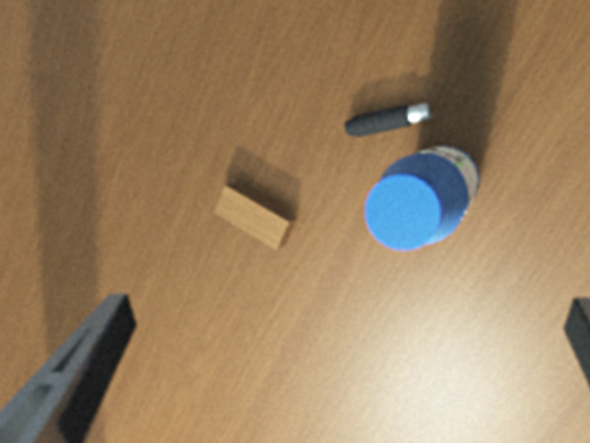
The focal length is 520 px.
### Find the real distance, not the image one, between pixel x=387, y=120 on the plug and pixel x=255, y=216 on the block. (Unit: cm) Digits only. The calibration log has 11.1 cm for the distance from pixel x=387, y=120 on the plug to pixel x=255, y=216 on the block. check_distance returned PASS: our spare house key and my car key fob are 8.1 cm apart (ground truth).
11.1

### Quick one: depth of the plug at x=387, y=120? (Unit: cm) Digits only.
31.3

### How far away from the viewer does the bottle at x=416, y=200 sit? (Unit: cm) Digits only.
19.9

